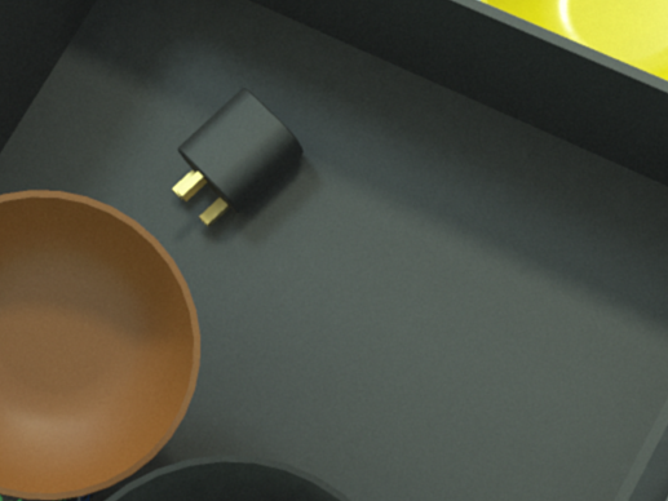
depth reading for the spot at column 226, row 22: 0.983 m
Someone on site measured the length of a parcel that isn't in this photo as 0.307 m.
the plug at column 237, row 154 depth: 0.92 m
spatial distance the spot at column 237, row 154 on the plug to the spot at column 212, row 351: 0.1 m
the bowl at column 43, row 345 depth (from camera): 0.865 m
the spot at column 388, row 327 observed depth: 0.909 m
